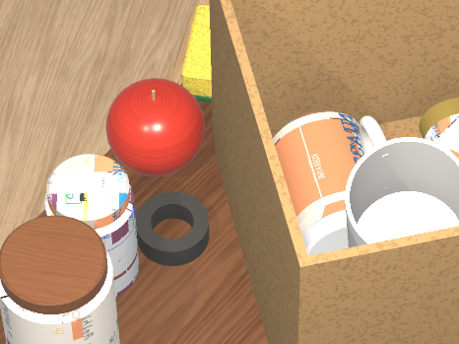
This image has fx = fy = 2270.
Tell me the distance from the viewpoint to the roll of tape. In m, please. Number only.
1.7

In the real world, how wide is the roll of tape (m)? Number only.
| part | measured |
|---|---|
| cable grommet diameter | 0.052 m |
0.05

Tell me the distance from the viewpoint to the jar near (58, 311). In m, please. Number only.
1.49

